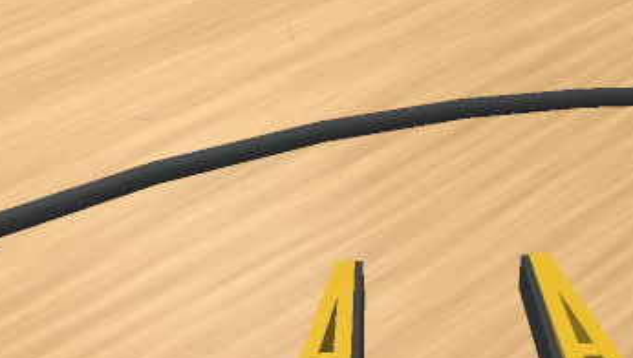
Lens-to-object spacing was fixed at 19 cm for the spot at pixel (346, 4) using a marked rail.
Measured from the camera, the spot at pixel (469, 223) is 17.5 cm away.
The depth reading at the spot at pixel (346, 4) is 19 cm.
